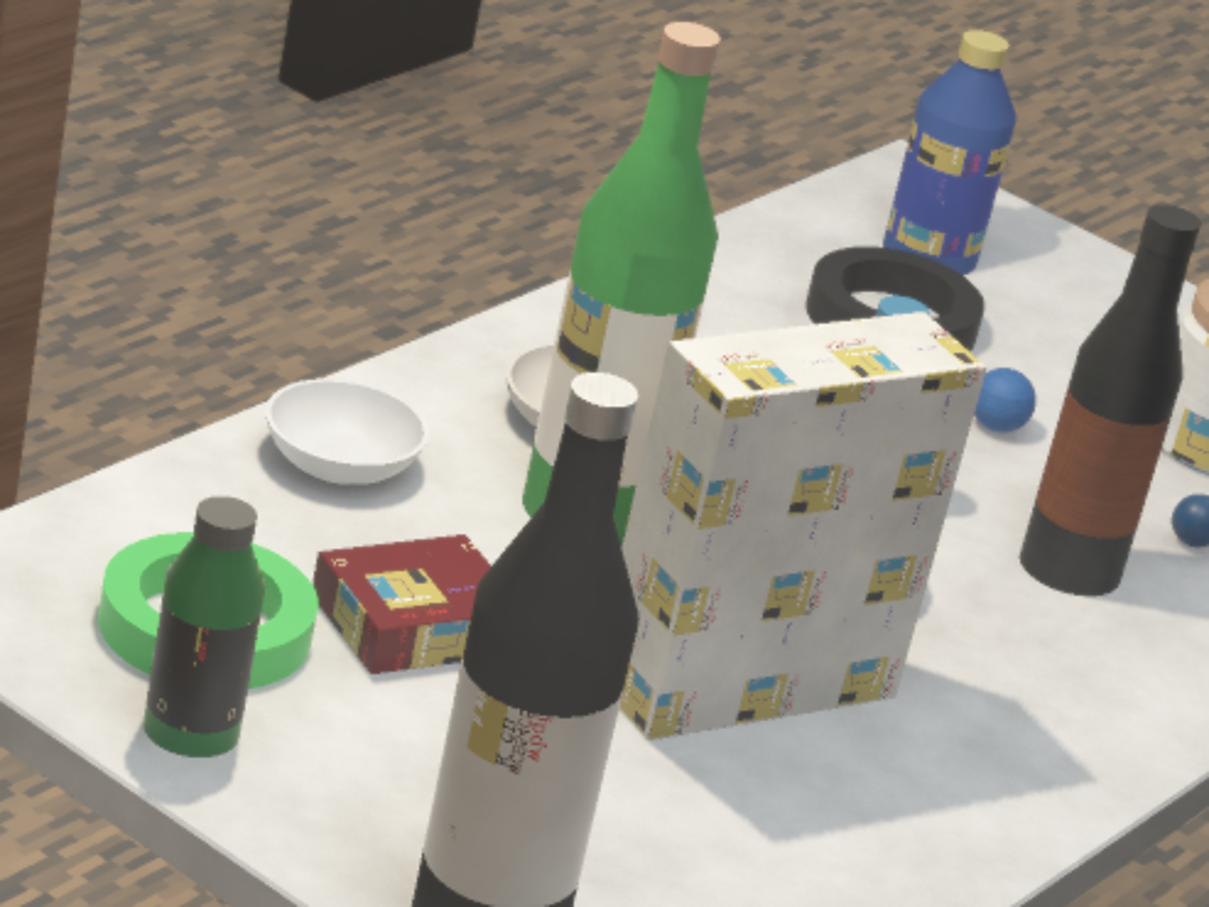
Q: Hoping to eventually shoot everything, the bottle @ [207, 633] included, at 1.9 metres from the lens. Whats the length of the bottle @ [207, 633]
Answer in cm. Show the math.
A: Distance from the camera ≈ 191.7 cm
Edges: (186, 756), (229, 497)
Size in pixels = √((229 - 186)² + (756 - 497)²) = 263 px
Focal length ≈ 3870 px
Actual size = distance from the camera × size in pixels / focal length = 191.7 × 263 / 3870 = 13.0 cm
